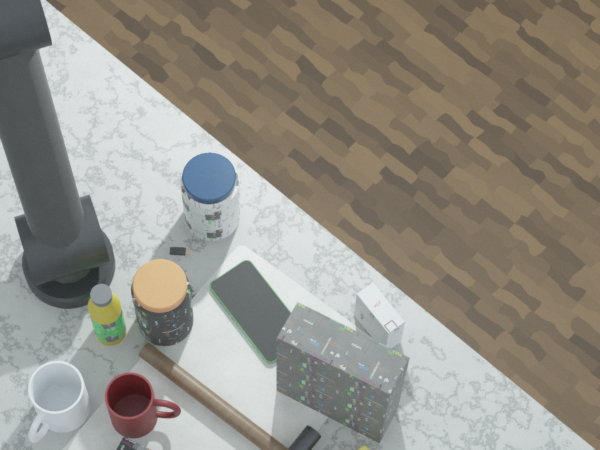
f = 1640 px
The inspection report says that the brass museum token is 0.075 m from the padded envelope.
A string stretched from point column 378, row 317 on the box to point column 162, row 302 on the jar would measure 0.31 m.
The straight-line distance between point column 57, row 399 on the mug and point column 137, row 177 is 0.37 m.
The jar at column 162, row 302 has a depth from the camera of 2.28 m.
